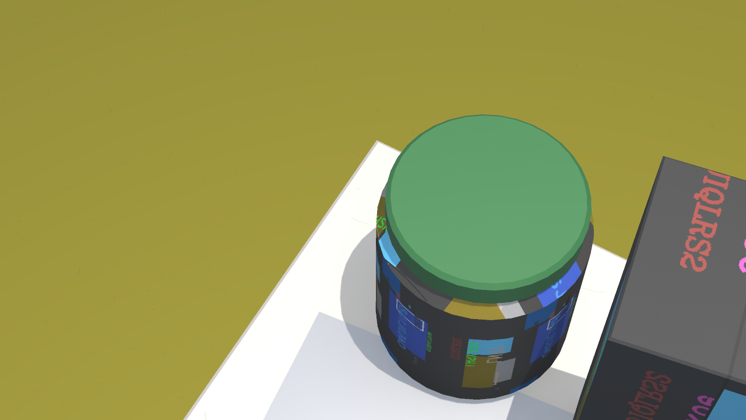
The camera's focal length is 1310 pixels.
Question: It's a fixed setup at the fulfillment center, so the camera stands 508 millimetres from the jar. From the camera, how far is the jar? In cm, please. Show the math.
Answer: Depth ≈ 50.8 cm, as given
There's nothing to calculate: the depth is 50.8 cm.
